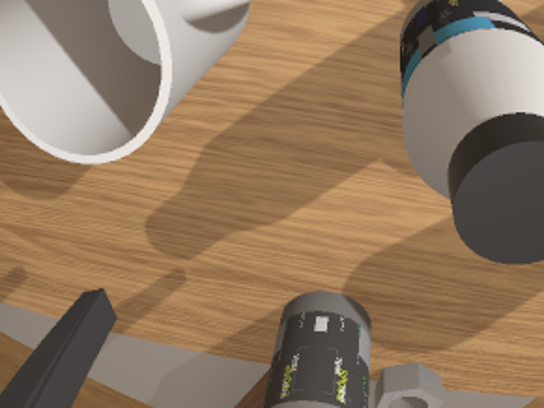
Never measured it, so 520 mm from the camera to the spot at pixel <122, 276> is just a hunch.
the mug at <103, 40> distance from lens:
195 mm
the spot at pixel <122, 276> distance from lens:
295 mm
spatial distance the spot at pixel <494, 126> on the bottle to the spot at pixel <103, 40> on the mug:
163 mm
